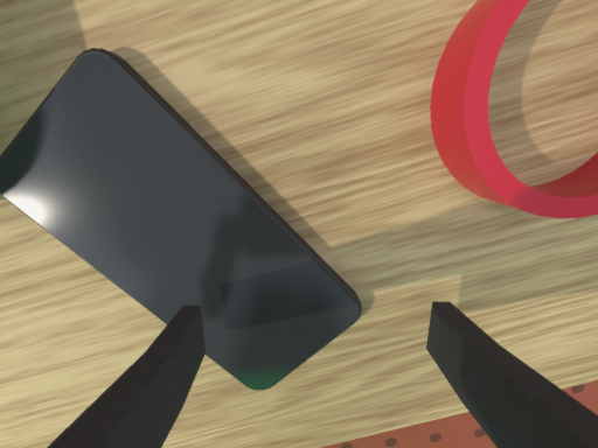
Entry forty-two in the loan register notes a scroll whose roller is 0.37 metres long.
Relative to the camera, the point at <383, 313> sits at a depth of 0.14 metres.
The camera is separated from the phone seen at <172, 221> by 0.12 metres.
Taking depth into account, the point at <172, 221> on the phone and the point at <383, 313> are 0.11 metres apart.
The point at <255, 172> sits 0.12 metres from the camera.
